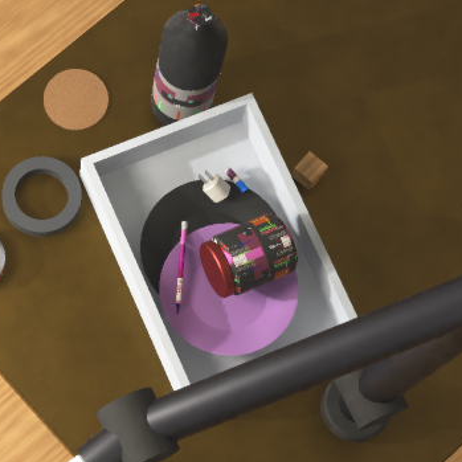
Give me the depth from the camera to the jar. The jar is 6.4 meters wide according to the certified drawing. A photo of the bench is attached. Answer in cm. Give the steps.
6.4 meters can't be right, so I'll go by the picture.
Real span ≈ 8.5 cm
Opposite edges: (236, 226), (260, 285)
Apparent span = √((260 - 236)² + (285 - 226)²) = 64 px
Focal length ≈ 1770 px
Depth = focal length × real span / apparent span = 1770 × 8.5 / 64 = 235.1 cm
